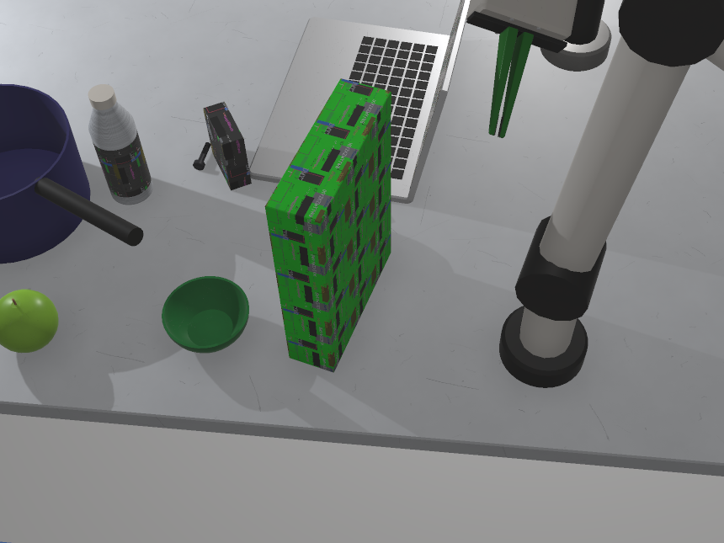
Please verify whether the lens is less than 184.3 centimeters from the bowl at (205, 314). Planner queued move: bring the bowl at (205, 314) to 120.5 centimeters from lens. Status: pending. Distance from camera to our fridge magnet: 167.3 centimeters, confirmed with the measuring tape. Yes
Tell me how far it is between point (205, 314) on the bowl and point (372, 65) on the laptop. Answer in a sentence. A straight line from point (205, 314) on the bowl to point (372, 65) on the laptop would be 46.4 centimeters long.
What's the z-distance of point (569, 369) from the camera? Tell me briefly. Along the camera's viewing axis, point (569, 369) is 106.4 centimeters out.
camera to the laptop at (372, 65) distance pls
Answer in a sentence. The laptop at (372, 65) has a depth from the camera of 139 centimeters.
